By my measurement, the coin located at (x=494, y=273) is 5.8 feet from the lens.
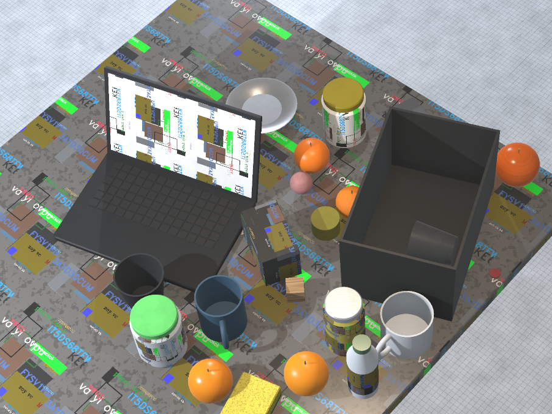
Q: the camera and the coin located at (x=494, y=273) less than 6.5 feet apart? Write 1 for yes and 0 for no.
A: 1
